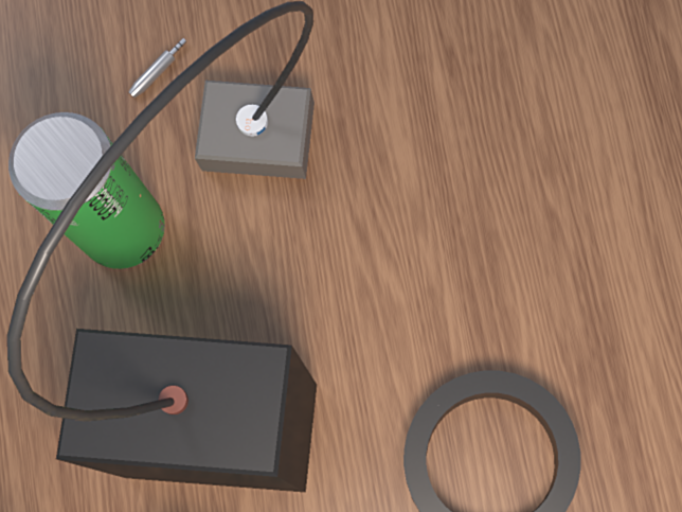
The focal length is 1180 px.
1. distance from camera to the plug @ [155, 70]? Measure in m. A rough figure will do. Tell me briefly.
0.77 m.
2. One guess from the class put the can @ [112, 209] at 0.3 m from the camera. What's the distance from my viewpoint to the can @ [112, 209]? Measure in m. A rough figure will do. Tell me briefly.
Approximately 0.65 m.
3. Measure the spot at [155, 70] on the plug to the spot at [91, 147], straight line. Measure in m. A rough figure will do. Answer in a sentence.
It's about 0.16 m.
